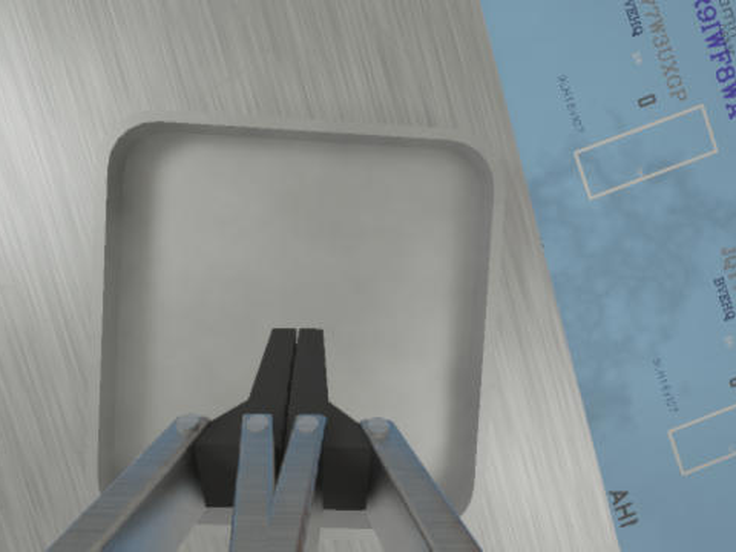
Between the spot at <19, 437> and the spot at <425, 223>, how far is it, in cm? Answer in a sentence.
It comes to 24 cm.
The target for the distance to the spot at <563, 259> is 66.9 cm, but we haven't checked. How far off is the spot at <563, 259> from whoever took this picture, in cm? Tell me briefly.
24.9 cm.
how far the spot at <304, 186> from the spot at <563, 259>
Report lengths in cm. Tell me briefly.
Close to 14.5 cm.
